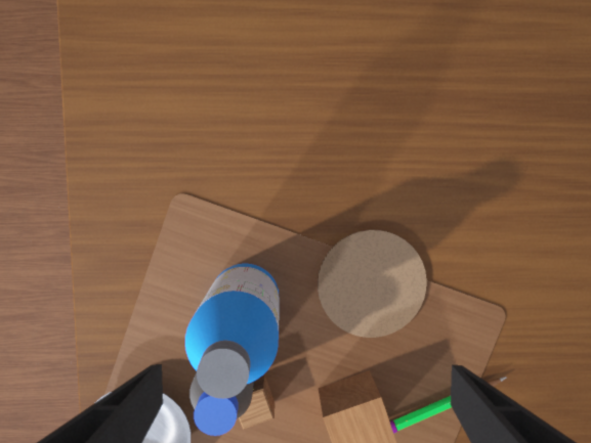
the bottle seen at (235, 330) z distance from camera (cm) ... 28.6
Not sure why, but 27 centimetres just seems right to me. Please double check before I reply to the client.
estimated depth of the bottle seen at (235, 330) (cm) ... 28.6
